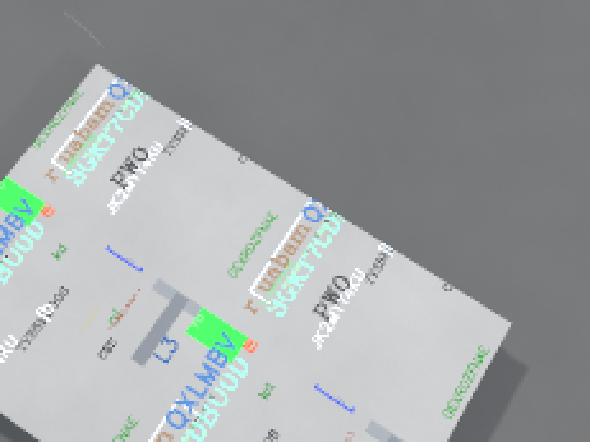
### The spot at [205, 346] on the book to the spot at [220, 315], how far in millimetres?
The straight-line distance between the spot at [205, 346] on the book and the spot at [220, 315] is 15 mm.

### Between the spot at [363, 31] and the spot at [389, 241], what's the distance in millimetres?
Taking depth into account, the spot at [363, 31] and the spot at [389, 241] are 115 mm apart.

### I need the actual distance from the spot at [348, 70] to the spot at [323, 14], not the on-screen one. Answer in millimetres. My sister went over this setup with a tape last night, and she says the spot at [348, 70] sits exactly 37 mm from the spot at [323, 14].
The vector from the spot at [348, 70] to the spot at [323, 14] has a length of 37 mm.

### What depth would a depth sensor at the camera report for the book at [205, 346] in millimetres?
The distance from the camera to the book at [205, 346] is 448 mm.

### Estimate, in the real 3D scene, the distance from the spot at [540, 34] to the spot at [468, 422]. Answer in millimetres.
The segment joining the spot at [540, 34] and the spot at [468, 422] has a length of 219 mm.

